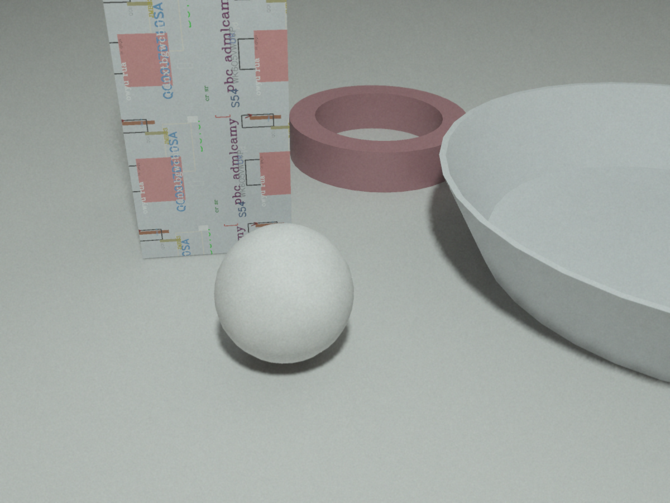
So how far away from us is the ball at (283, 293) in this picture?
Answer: 241 millimeters
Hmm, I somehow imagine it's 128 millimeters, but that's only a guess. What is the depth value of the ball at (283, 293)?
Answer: 241 millimeters
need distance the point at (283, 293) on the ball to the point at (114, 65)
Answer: 120 millimeters
